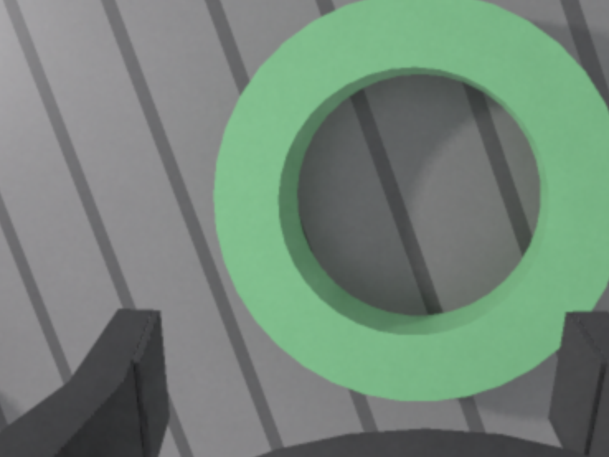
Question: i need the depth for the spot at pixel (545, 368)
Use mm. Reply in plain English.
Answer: The camera is 228 mm from the spot at pixel (545, 368).

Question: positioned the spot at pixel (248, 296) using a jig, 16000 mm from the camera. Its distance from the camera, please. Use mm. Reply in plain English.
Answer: Roughly 222 mm. The 16000 mm figure must have the wrong number or unit.

